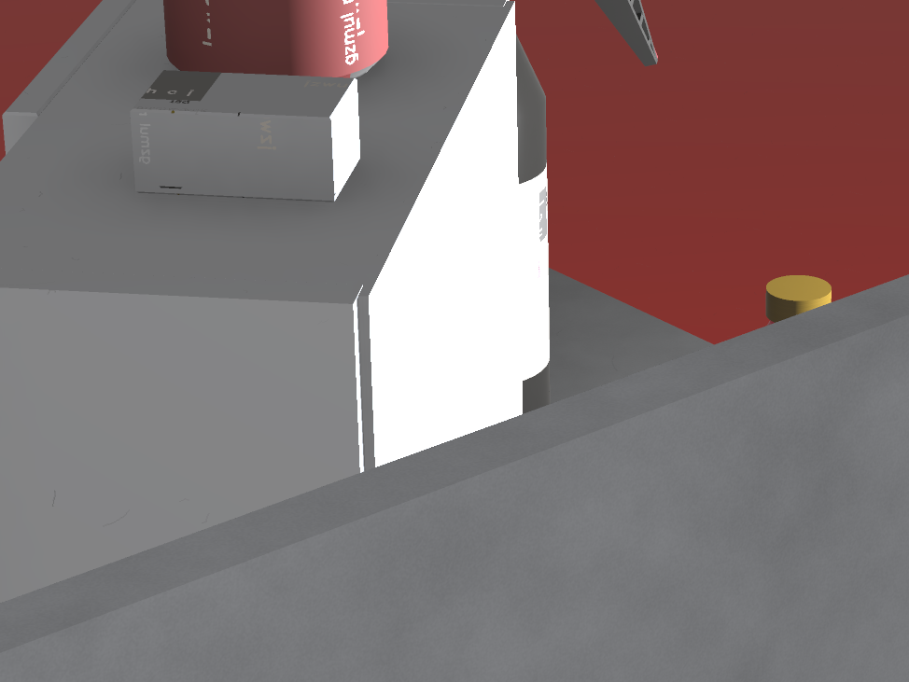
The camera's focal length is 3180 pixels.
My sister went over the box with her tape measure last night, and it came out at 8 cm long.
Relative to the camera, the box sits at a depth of 110 cm.
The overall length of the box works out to 8 cm.
